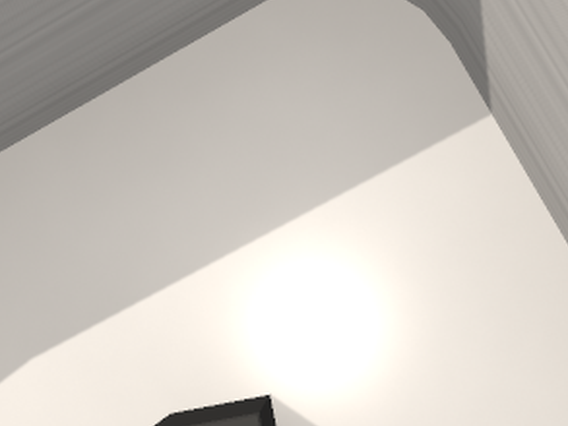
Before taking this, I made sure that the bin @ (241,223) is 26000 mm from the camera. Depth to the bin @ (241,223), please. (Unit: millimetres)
It looks closer to 163 mm, so I'd double-check that 26000 mm.

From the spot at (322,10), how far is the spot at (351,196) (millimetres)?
Estimated: 51 mm.

